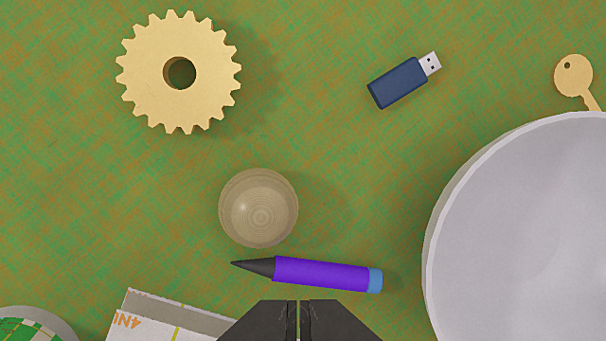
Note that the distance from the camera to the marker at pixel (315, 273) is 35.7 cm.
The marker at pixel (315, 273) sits 35.7 cm from the camera.
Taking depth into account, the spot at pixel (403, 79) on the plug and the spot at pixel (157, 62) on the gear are 16.7 cm apart.
